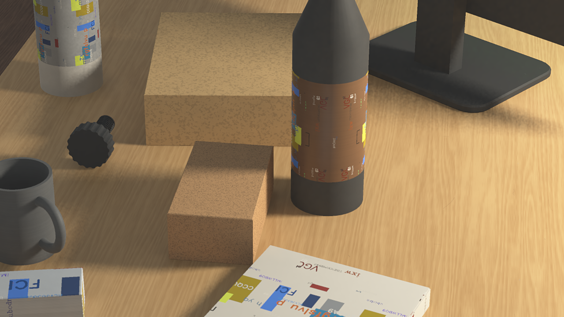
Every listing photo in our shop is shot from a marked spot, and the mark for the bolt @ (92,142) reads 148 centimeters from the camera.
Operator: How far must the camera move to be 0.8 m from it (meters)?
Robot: 0.68 m
